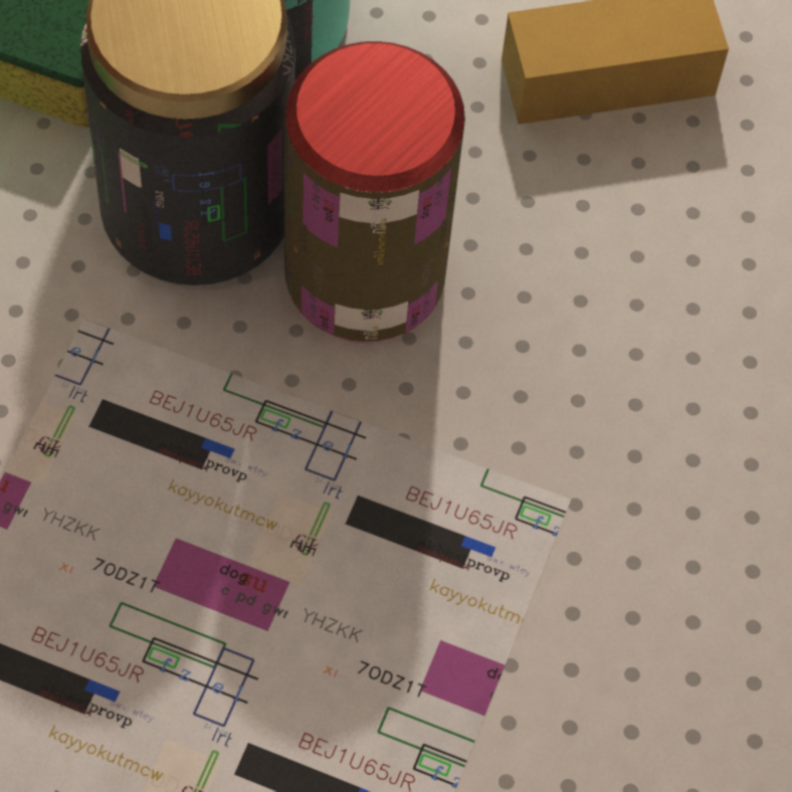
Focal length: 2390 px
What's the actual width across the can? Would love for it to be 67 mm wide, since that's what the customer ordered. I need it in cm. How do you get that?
Depth ≈ 89.3 cm
Endpoints: (286, 190), (455, 192)
Size in the image = √((455 - 286)² + (192 - 190)²) = 169 px
True size = depth · size in the image / focal length = 89.3 · 169 / 2390 = 6.3 cm
